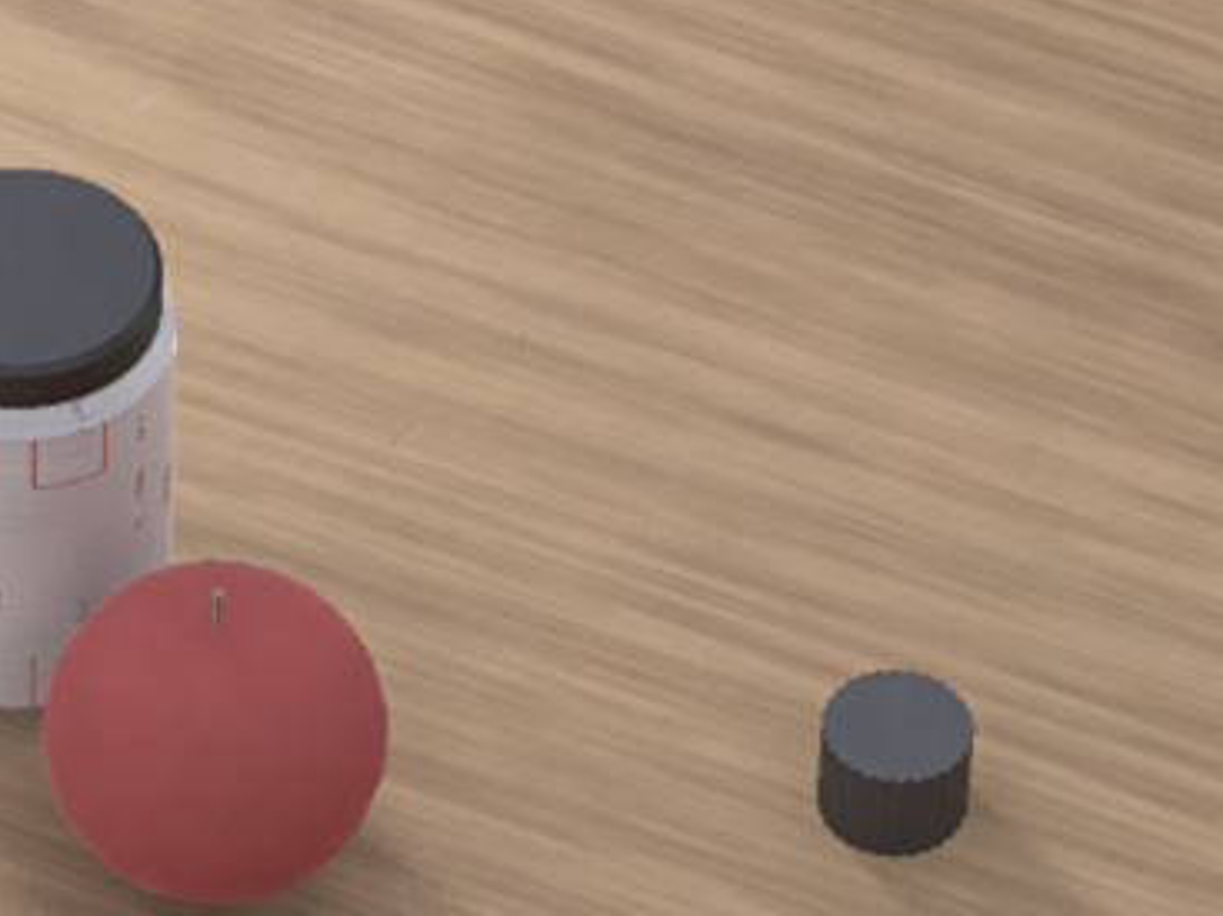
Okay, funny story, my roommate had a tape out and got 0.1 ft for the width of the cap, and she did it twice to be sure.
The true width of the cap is 0.1 ft.
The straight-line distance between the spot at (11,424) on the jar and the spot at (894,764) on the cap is 0.6 ft.
